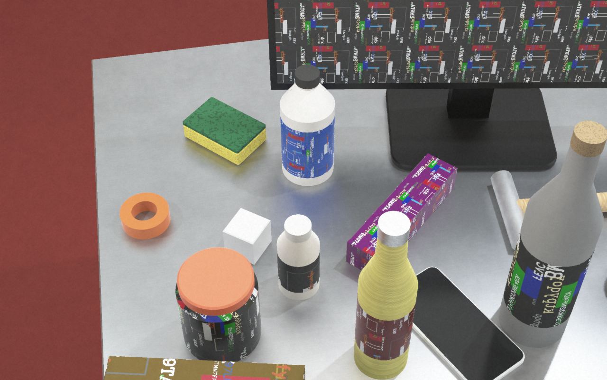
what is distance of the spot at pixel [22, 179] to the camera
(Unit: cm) ~203.8 centimeters
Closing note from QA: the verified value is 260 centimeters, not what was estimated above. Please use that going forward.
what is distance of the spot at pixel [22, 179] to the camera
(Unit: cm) 260 centimeters
